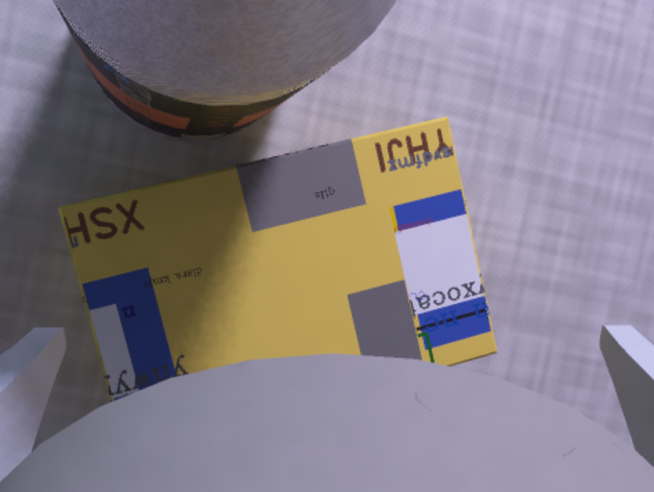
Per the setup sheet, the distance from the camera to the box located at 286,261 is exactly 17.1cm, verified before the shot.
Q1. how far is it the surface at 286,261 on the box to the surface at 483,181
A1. I get 6.1cm.

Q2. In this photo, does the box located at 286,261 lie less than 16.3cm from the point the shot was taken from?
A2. No.

